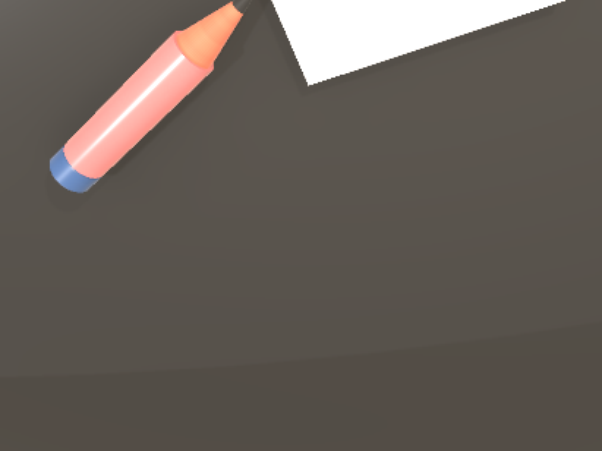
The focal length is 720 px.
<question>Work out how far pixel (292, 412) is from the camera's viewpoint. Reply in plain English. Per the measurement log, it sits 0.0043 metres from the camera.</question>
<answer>About 0.378 metres, going by the photo. Is 0.0043 metres a typo?</answer>
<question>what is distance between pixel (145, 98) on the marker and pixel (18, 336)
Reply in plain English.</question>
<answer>They're about 0.161 metres apart.</answer>
